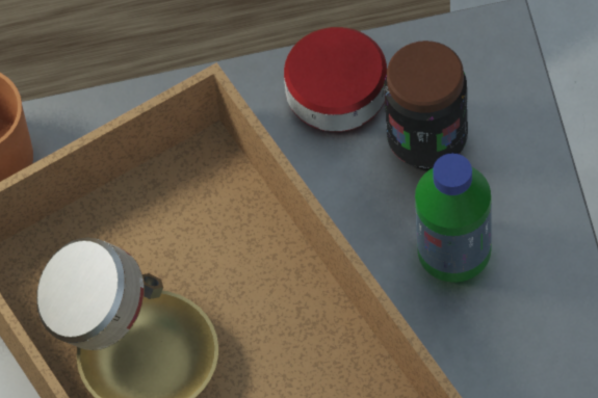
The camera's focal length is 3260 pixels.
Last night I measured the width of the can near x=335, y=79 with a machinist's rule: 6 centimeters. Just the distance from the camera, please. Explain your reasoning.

True size = 6.0 cm (your figure)
Edges: (284, 79), (384, 79)
Size in pixels = 384 − 284 = 100 px
Depth = focal length × true size / size in pixels = 3260 × 6.0 / 100 = 195.6 cm
